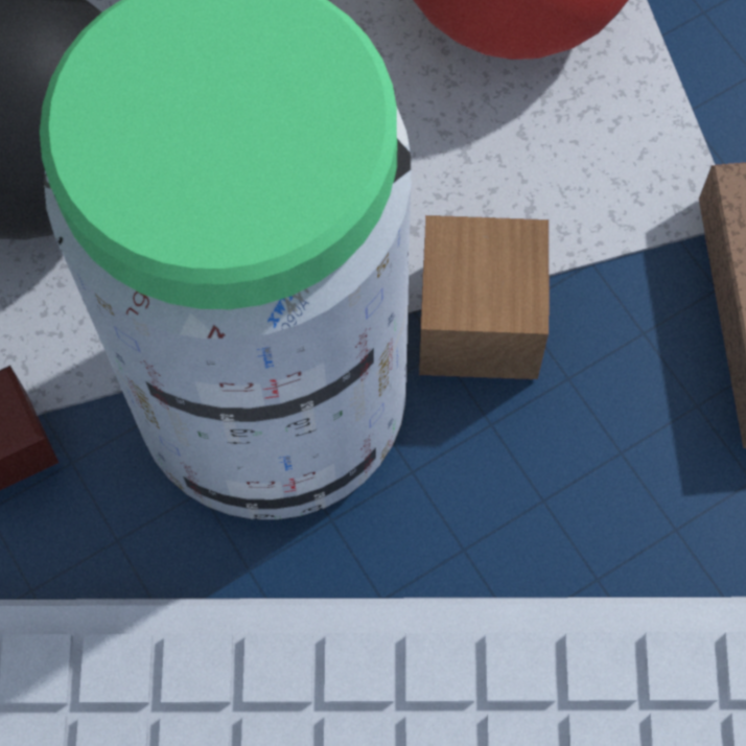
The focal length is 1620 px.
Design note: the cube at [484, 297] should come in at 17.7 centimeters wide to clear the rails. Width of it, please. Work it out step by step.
Distance from the camera ≈ 39.8 cm
Edges: (423, 294), (548, 299)
Size in the image = √((548 - 423)² + (299 - 294)²) = 125 px
True size = distance from the camera · size in the image / focal length = 39.8 · 125 / 1620 = 3.1 cm
